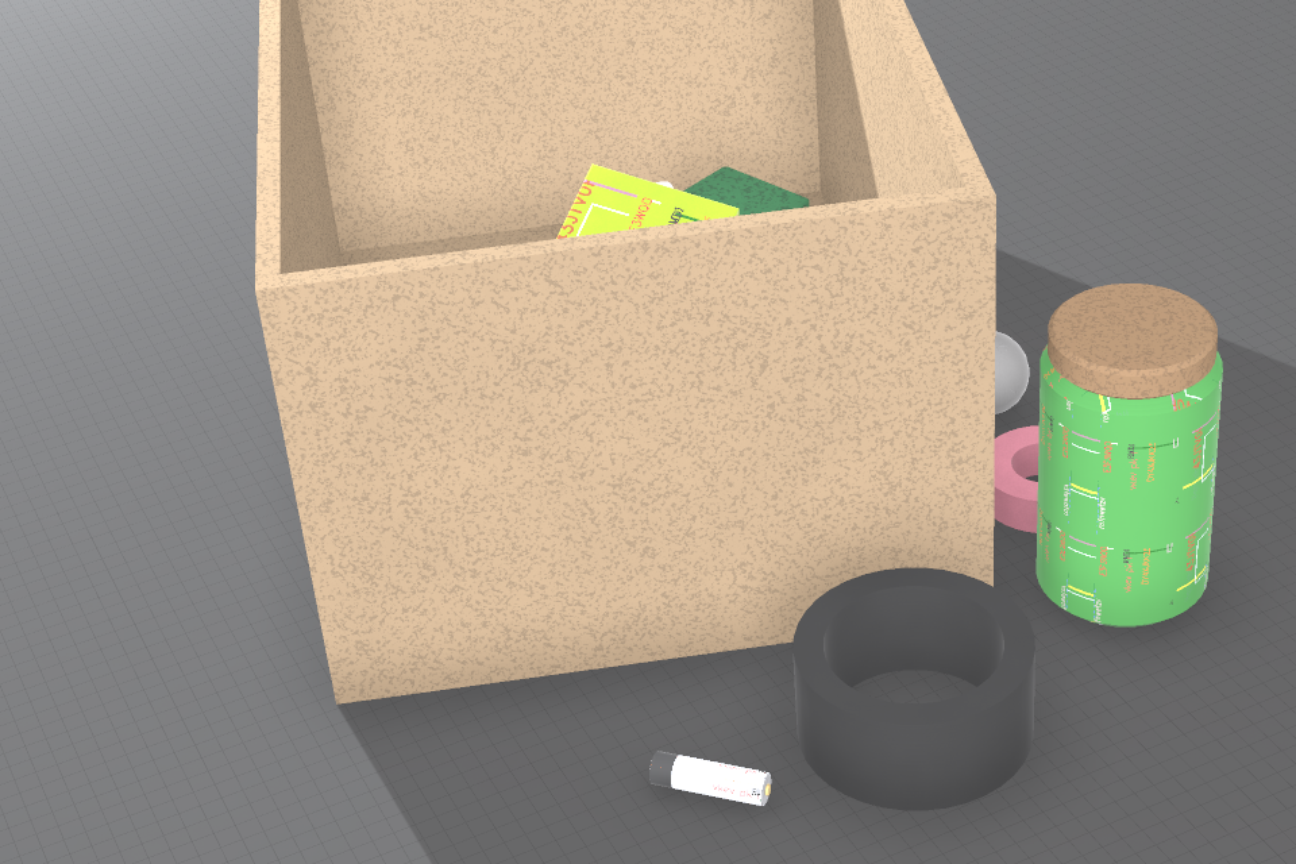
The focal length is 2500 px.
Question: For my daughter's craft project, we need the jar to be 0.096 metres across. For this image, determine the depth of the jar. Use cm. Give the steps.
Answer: True size ≈ 7.6 cm
Edge pixels: (1038, 453), (1215, 457)
Size in the image = √((1215 − 1038)² + (457 − 453)²) = 177 px
Distance from the camera = focal length × true size ÷ size in the image = 2500 × 7.6 ÷ 177 = 107.3 cm
